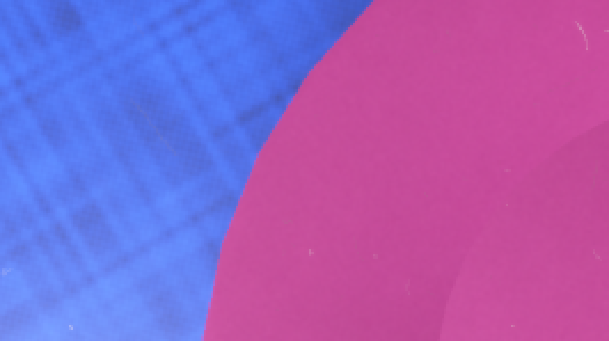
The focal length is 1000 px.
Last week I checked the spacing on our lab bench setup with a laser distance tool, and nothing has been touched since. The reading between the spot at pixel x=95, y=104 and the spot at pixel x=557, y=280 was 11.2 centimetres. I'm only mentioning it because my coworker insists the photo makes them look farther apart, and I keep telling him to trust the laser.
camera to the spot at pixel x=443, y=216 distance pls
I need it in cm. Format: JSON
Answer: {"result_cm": 22}
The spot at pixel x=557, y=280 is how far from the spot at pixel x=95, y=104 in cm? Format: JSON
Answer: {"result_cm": 11.2}
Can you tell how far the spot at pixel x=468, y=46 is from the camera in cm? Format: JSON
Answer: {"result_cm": 21.1}
